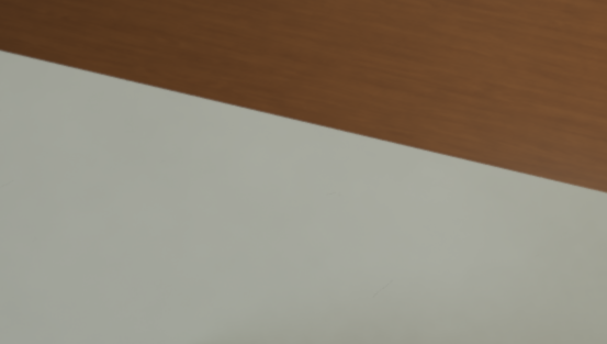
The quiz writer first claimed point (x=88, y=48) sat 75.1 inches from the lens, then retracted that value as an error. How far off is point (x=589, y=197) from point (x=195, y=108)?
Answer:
8.1 inches
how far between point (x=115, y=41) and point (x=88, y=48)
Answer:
Somewhere around 2.7 inches.
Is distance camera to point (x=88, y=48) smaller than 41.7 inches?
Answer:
No.
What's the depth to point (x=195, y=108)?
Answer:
The camera is 11.7 inches from point (x=195, y=108).
